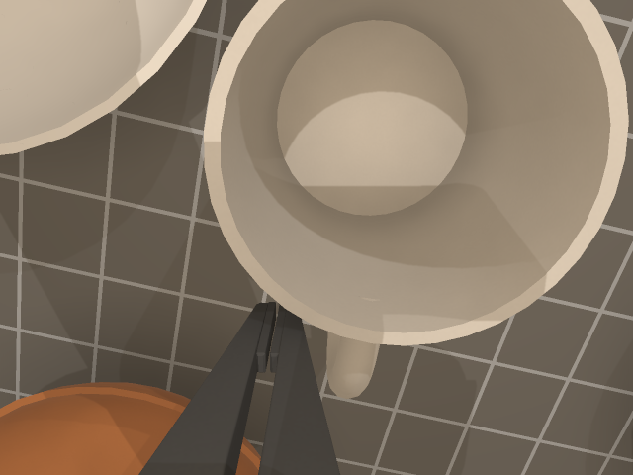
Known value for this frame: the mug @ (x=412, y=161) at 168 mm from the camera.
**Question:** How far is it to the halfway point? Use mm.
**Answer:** That comes to 84 mm.

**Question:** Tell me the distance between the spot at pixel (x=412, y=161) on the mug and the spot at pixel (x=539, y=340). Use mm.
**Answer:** The 3D distance between the spot at pixel (x=412, y=161) on the mug and the spot at pixel (x=539, y=340) comes to 97 mm.

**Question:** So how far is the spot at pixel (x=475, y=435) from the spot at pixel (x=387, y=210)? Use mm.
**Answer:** From the spot at pixel (x=475, y=435) to the spot at pixel (x=387, y=210) it is 118 mm.

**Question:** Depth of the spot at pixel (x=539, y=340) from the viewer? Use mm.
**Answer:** The spot at pixel (x=539, y=340) sits 194 mm from the camera.

